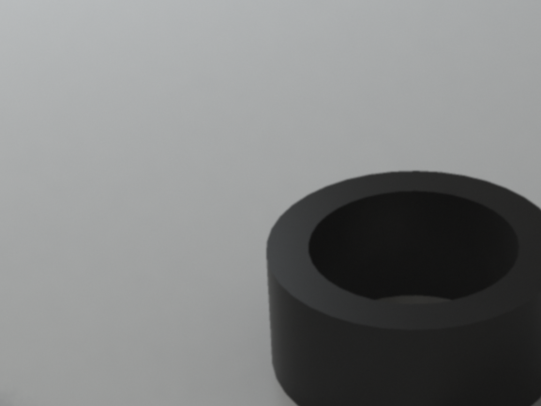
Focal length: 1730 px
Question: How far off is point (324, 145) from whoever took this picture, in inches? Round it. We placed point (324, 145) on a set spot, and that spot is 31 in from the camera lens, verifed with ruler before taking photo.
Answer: 31

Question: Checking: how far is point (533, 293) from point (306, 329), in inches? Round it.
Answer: 3

